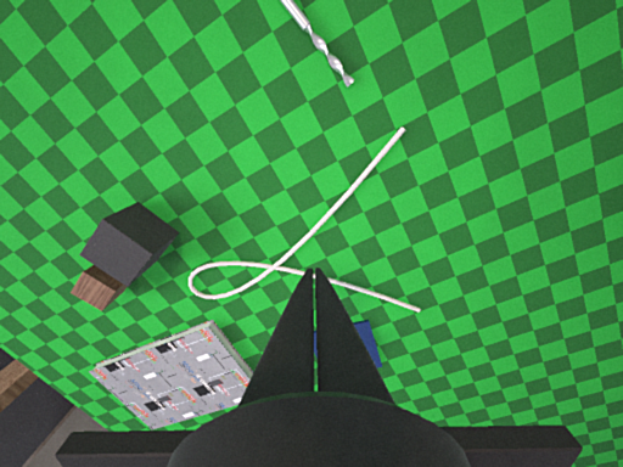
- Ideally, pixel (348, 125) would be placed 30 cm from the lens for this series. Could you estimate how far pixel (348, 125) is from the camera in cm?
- 22.8 cm.
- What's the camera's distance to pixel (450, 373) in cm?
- 33.8 cm.
